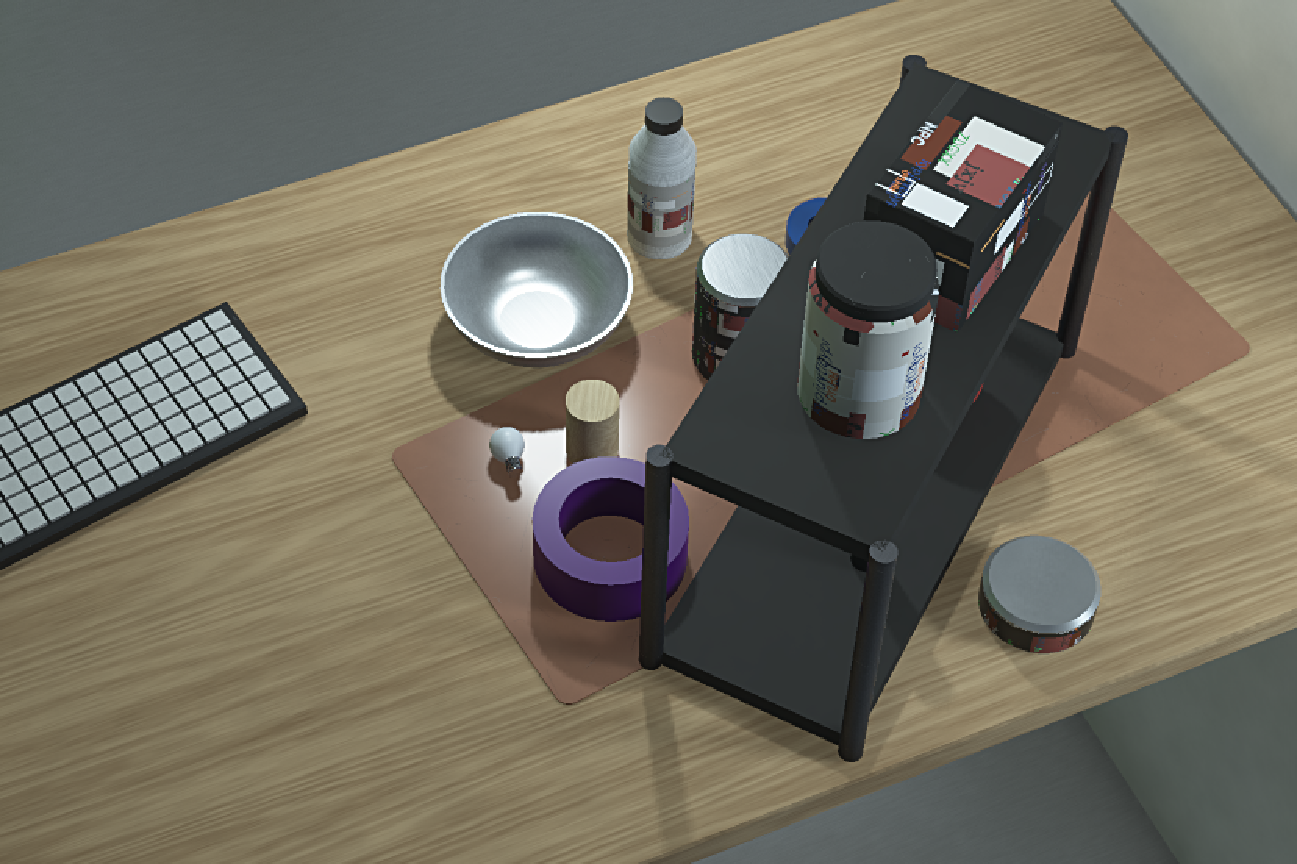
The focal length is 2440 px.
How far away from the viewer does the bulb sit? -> Its depth is about 1.86 m.
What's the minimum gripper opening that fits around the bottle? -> It's about 0.05 m across.
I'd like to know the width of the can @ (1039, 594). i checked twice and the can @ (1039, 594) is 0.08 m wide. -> 0.08 m wide.
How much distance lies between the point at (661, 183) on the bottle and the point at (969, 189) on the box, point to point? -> It comes to 0.38 m.
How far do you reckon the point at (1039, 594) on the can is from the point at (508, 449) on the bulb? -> I get 0.4 m.
